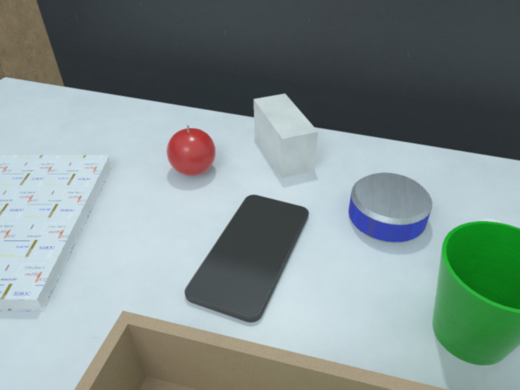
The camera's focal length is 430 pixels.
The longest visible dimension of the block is 12.2 cm.
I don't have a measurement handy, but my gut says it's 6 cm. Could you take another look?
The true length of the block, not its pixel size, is 12.2 cm.
